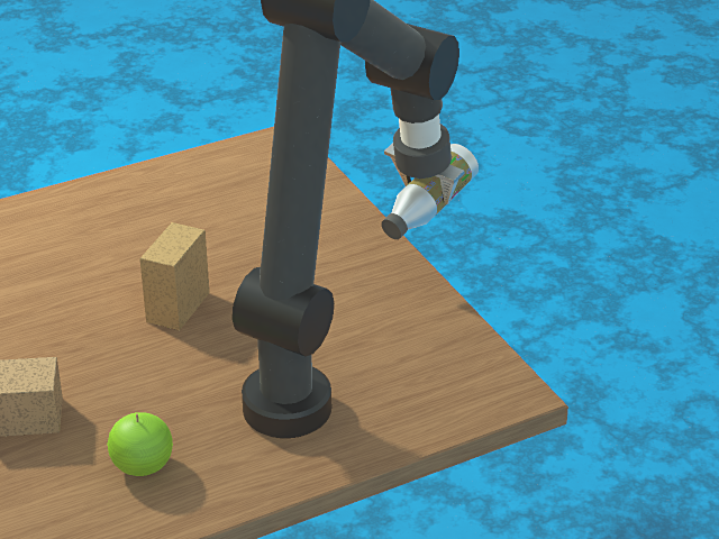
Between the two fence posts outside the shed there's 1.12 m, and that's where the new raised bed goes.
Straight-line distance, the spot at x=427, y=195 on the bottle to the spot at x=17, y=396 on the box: 0.54 m.
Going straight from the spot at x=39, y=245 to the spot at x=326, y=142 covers 0.58 m.
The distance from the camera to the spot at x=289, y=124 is 1.65 m.
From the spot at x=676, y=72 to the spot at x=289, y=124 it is 2.32 m.
